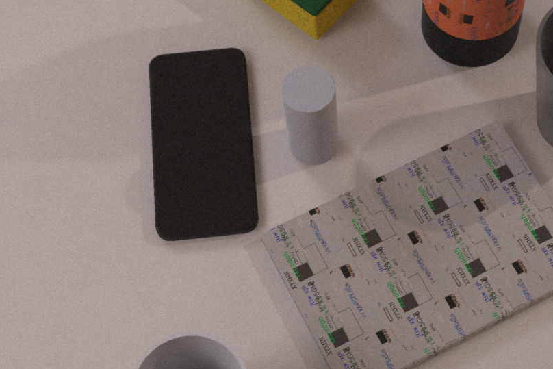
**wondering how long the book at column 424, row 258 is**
195mm.

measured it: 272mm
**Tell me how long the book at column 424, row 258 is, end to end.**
272mm.

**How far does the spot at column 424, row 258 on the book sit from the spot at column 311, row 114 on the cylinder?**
182mm.

